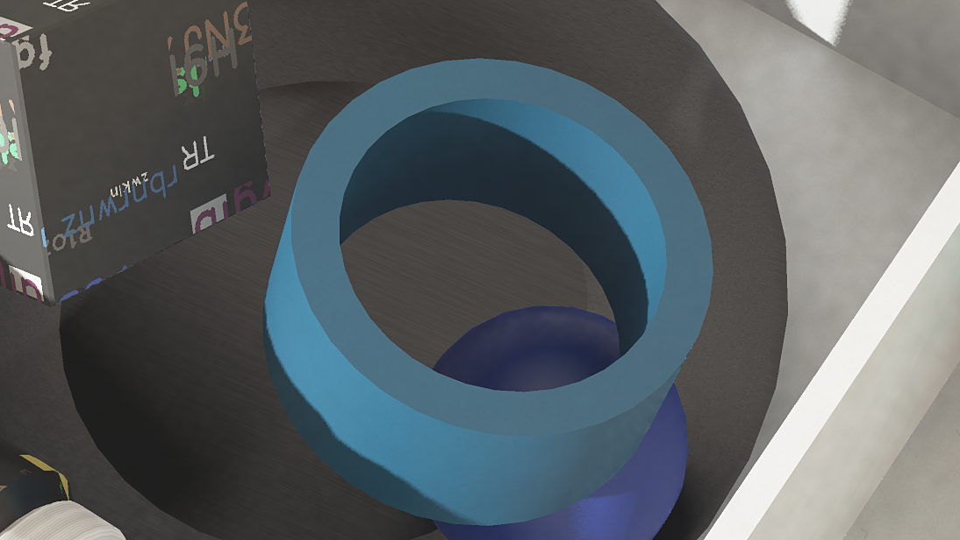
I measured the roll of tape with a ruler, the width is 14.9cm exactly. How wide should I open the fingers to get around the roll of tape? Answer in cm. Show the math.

Real size = 14.9 cm (from the question)
Answer: 14.9 cm
